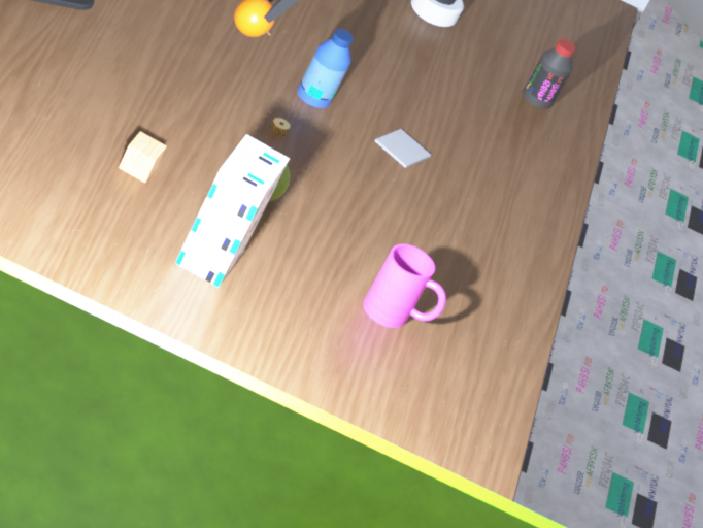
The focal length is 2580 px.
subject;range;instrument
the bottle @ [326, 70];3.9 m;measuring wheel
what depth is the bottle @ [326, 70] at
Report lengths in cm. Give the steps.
Distance ~ 390.0 cm (your figure)
There's nothing to calculate: the depth is 390.0 cm.
